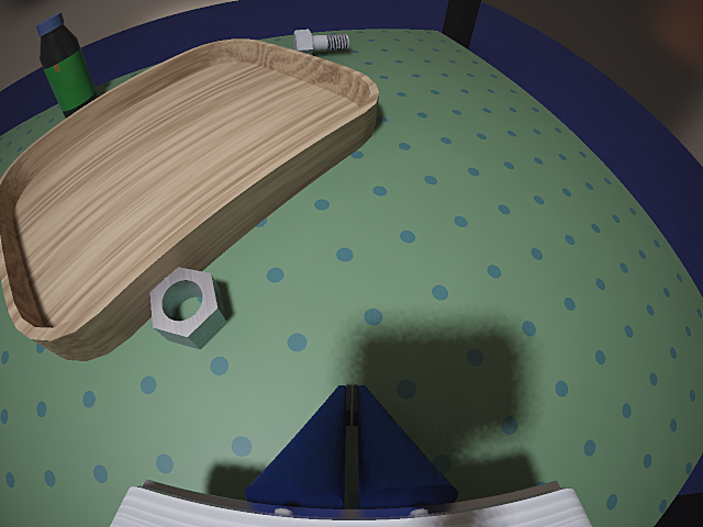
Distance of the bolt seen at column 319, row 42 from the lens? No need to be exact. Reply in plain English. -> It's about 30cm away.
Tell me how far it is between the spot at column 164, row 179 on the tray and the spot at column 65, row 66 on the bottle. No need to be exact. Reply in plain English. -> 21cm or so.
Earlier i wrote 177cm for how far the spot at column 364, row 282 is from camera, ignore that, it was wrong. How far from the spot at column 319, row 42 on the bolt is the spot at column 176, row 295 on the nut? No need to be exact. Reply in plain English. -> Around 30cm.
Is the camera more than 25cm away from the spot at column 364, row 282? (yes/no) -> no
